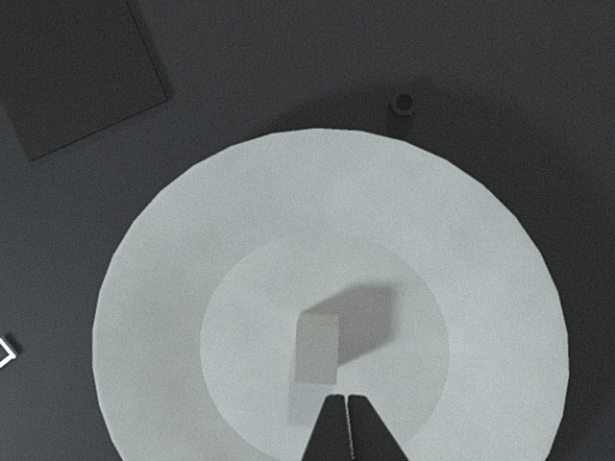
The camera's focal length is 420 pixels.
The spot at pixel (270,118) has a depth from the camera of 22.6cm.
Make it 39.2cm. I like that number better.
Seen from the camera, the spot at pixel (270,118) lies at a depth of 22.6cm.
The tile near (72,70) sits 22.8cm from the camera.
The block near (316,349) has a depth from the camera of 21.6cm.
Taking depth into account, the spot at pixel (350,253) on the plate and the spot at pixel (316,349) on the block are 5.4cm apart.
